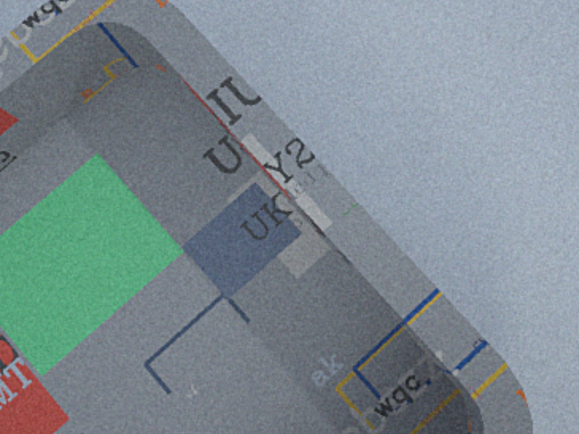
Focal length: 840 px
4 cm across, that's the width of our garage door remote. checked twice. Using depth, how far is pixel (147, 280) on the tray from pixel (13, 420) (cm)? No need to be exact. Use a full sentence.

From pixel (147, 280) on the tray to pixel (13, 420) it is 4 cm.

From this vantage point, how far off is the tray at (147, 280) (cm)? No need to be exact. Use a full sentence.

Measured from the camera, the tray at (147, 280) is 16 cm away.

